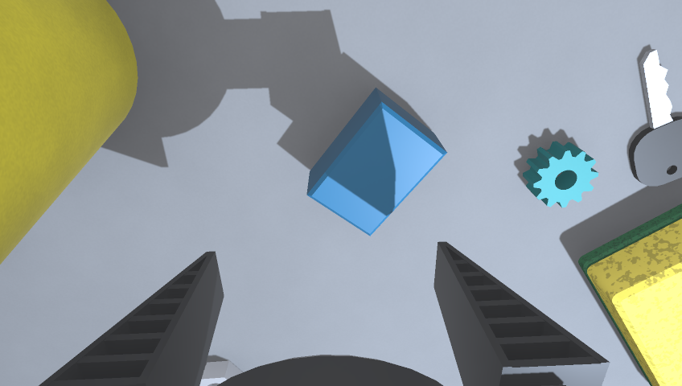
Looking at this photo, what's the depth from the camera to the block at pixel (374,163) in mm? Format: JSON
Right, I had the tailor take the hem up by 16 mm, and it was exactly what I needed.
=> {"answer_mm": 138}
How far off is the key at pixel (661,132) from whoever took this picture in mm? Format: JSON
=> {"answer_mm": 155}
